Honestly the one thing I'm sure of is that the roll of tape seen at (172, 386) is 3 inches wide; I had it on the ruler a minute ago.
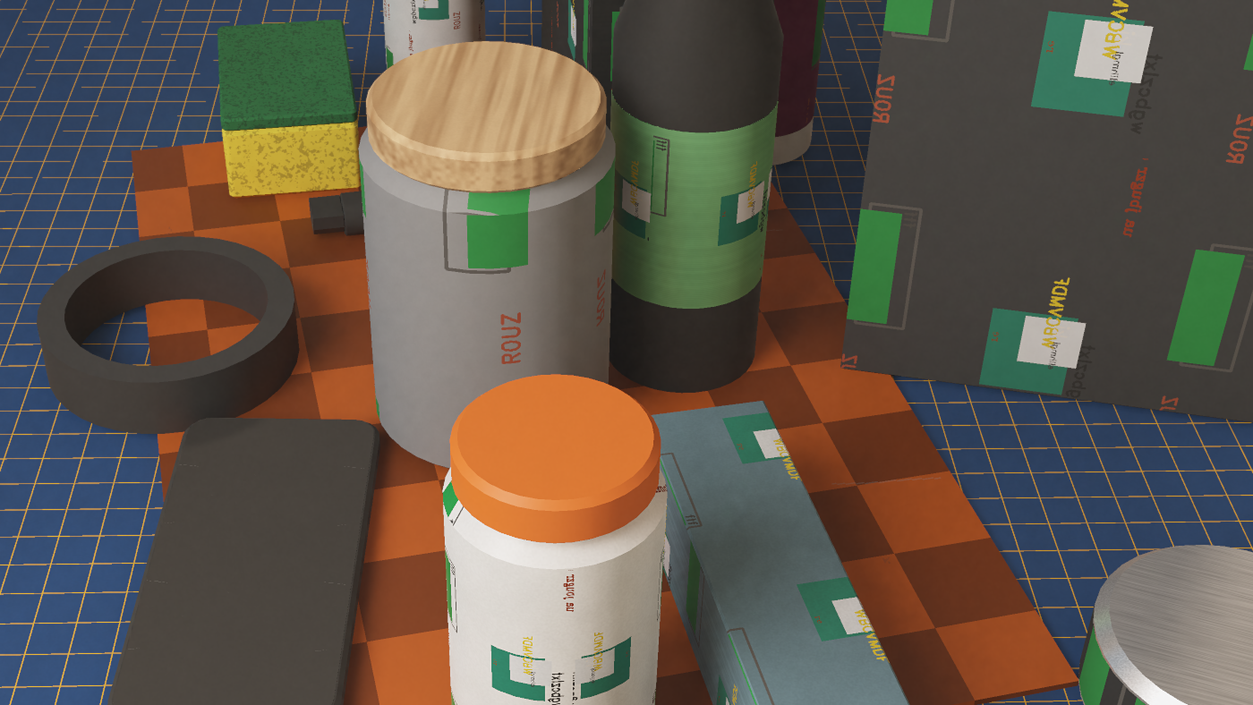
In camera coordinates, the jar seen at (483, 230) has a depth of 19 inches.
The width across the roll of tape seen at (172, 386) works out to 3 inches.
